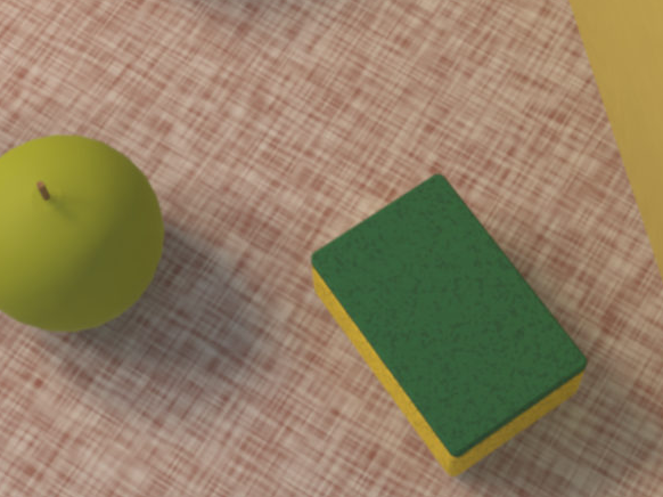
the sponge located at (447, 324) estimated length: 0.09 m
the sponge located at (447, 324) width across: 0.061 m
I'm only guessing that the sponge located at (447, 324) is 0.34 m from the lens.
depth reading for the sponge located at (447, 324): 0.535 m
